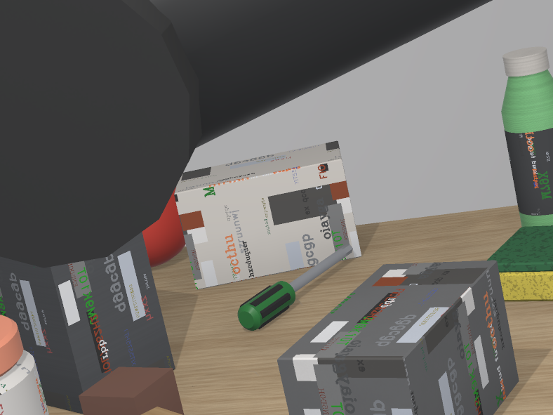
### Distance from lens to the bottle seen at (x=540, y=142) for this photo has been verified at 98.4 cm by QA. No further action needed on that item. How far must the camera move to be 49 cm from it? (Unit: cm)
49.4 cm

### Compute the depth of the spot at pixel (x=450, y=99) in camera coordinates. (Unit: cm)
381.3 cm

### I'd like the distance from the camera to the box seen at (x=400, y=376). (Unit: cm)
66 cm

